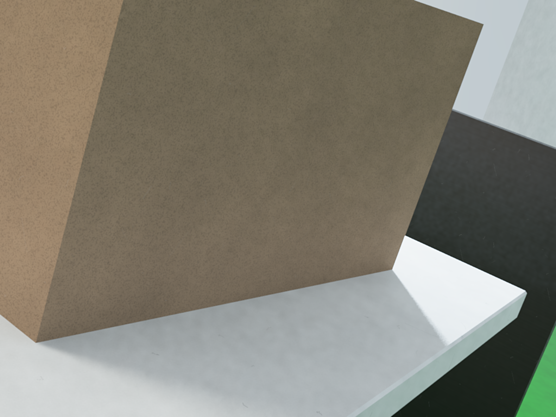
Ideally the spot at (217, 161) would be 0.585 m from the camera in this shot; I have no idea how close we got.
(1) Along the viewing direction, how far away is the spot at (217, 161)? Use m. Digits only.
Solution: 0.485
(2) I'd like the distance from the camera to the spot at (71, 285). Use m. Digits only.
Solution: 0.434
